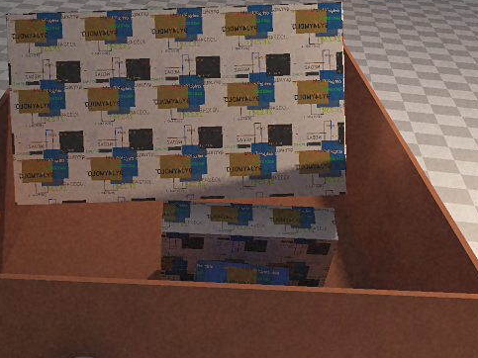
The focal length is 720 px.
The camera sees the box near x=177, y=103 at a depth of 68 cm.
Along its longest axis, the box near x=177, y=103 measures 32 cm.
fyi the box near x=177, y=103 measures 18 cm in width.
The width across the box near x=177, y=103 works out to 18 cm.
